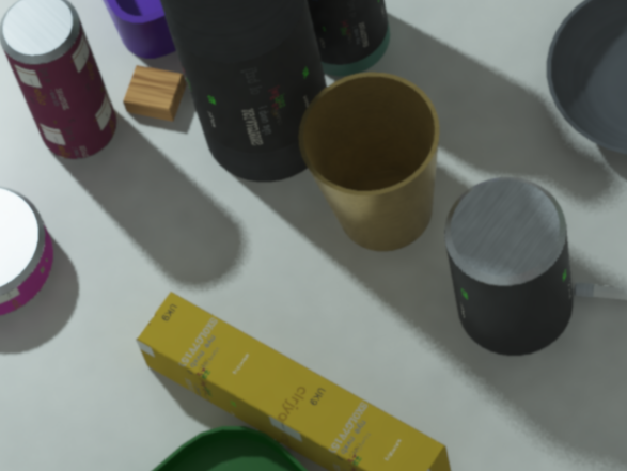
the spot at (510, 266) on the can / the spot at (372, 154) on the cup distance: 0.2 m
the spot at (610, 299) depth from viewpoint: 1.7 m
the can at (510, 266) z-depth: 1.6 m
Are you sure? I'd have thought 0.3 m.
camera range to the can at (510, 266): 1.6 m
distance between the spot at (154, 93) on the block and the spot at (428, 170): 0.2 m
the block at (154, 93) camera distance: 1.8 m
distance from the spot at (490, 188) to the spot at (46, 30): 0.3 m
